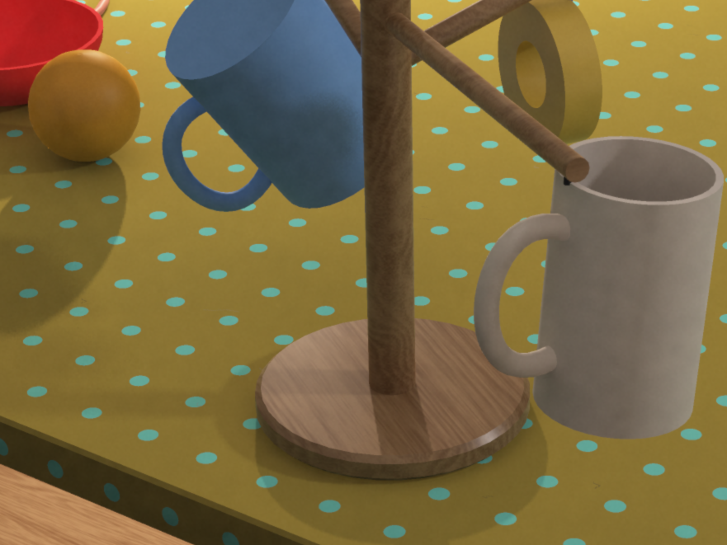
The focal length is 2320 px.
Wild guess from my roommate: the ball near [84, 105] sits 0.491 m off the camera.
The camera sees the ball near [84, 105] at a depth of 1.347 m.
